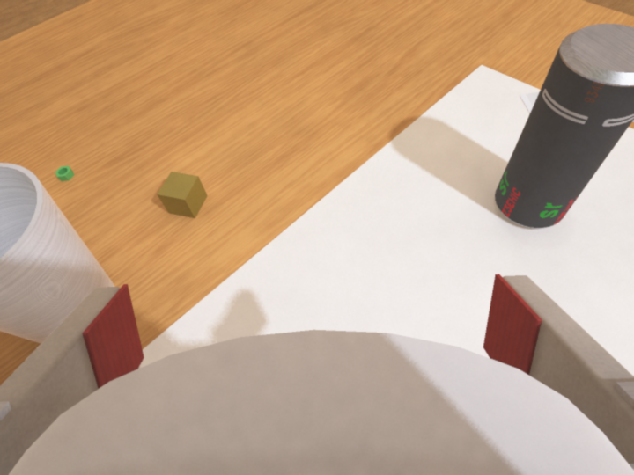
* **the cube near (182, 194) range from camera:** 32.7 cm.
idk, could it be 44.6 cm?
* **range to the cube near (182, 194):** 32.7 cm.
